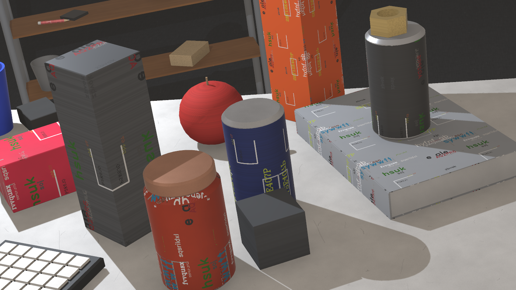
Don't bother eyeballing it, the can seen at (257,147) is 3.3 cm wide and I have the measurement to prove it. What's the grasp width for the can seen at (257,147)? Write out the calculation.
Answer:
Real size = 3.3 cm (given)
So the width is 3.3 cm.
